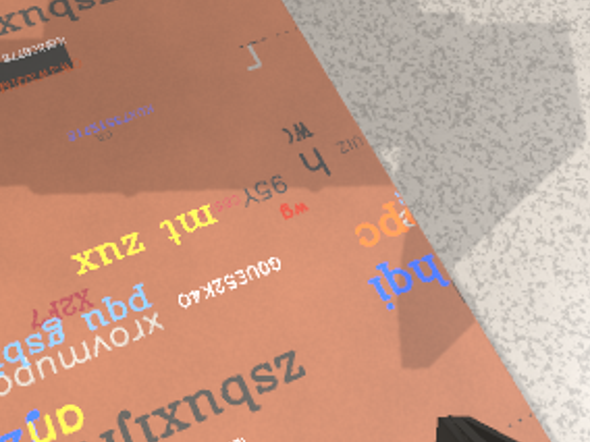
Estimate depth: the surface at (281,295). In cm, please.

13.6

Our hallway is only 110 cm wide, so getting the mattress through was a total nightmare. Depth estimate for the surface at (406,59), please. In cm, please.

18.1

